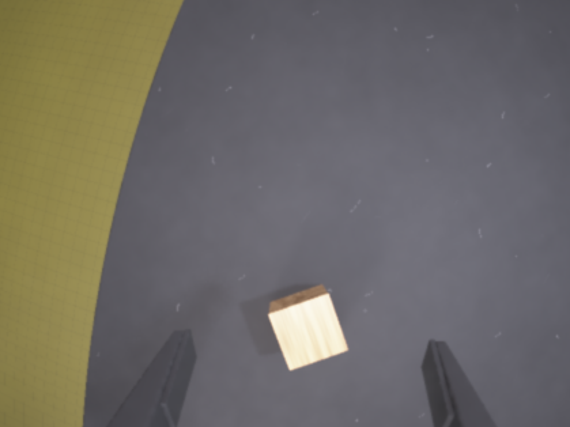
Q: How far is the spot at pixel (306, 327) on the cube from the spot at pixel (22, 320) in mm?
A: 1328
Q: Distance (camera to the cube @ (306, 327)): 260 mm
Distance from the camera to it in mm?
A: 260
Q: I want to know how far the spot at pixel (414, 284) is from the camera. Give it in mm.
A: 301
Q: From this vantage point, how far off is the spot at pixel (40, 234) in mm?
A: 1192
